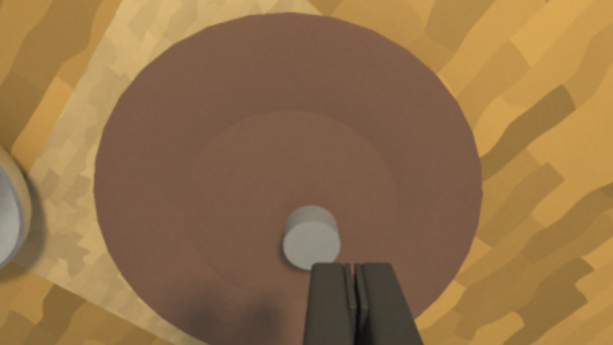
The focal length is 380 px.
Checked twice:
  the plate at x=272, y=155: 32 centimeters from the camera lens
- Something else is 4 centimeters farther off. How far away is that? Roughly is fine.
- 36 centimeters
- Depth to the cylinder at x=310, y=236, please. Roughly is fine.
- 32 centimeters
